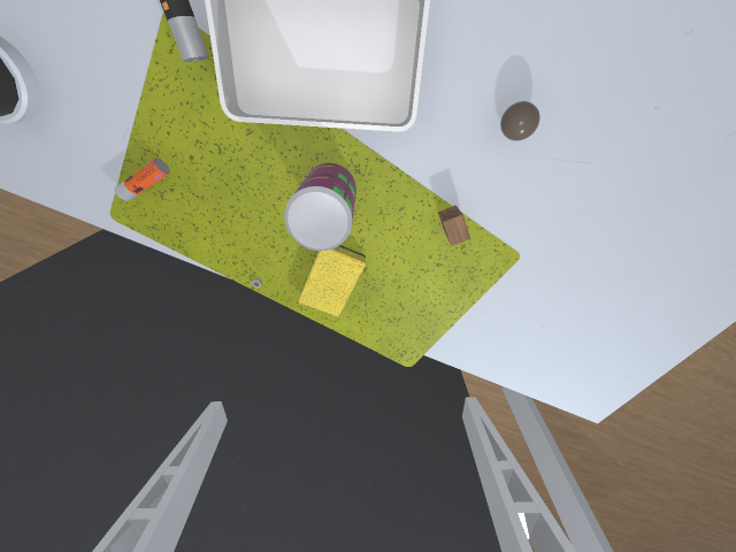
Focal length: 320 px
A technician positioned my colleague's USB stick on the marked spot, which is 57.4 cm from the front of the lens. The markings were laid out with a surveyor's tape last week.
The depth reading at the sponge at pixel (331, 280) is 45.3 cm.
